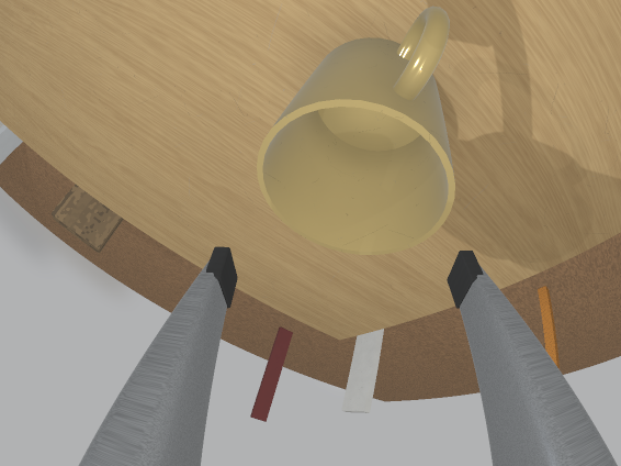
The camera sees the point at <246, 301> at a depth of 2.785 m.
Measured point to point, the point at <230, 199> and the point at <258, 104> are 0.125 m apart.
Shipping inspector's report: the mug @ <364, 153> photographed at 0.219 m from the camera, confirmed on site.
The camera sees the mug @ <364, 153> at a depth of 0.219 m.
